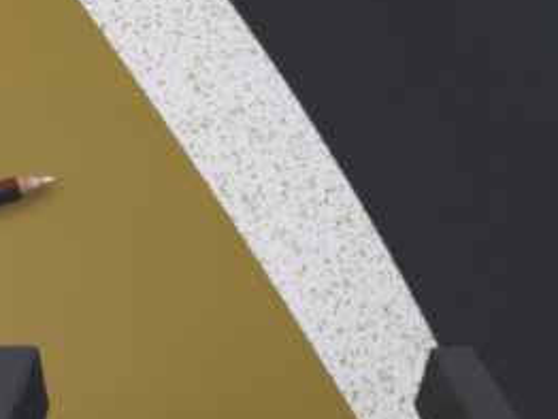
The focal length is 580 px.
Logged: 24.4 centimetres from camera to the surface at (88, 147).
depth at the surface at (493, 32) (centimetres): 204.1
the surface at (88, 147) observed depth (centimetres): 24.4
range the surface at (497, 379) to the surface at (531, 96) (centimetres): 114.5
